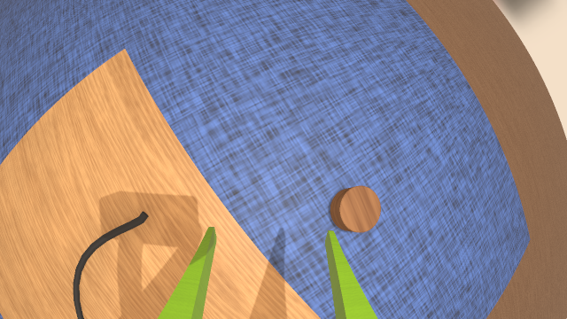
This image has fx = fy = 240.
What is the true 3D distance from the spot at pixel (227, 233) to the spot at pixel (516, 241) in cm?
45 centimeters.

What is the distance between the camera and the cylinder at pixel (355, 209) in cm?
19 centimeters.

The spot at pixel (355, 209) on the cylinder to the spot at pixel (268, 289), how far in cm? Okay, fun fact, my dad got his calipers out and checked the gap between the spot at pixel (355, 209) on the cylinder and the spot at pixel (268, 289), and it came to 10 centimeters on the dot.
10 centimeters.

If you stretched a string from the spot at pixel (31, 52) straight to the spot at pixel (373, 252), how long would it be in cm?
50 centimeters.

